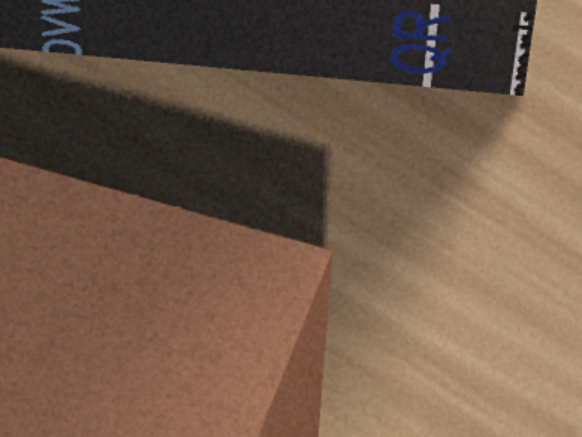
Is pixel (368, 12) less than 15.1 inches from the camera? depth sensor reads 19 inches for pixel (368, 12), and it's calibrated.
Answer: no
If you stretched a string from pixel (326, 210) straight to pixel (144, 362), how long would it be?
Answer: Straight line: 3.1 inches.
